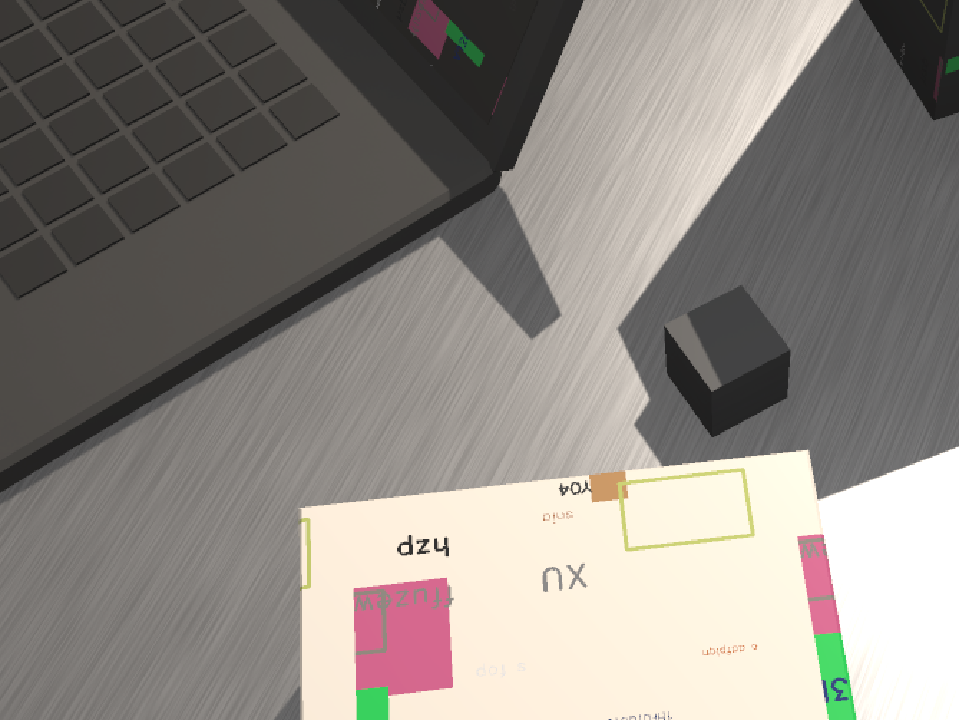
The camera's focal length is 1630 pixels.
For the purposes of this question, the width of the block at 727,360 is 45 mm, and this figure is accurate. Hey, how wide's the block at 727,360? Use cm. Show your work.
Physical size ~ 4.5 cm (from the question)
There's nothing to calculate: the width is 4.5 cm.
